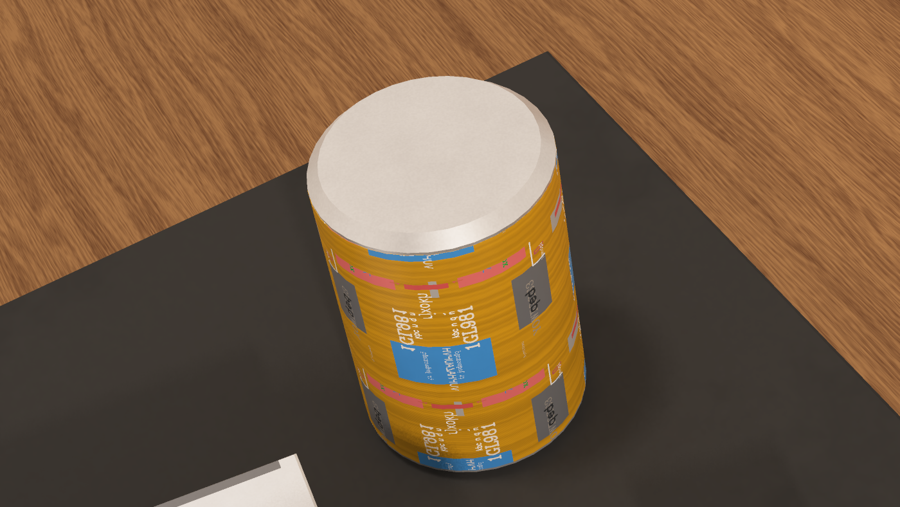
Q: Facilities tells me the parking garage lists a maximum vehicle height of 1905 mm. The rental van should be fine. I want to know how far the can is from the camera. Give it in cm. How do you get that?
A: Physical span ≈ 7.2 cm
Edges: (335, 294), (570, 254)
Span in pixels = sqrt((570 - 335)^2 + (294 - 254)^2) = 238 px
Focal length ≈ 1890 px
Depth = focal length * physical span / span in pixels = 1890 * 7.2 / 238 = 57.2 cm
